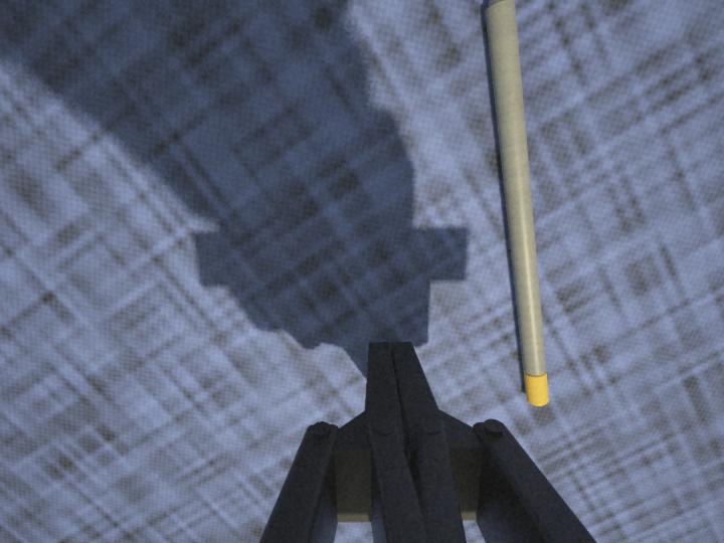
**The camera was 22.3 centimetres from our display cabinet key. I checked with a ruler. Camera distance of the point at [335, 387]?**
14.2 centimetres

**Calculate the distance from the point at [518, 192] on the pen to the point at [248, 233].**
9.2 centimetres

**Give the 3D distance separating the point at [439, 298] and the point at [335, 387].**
5.6 centimetres

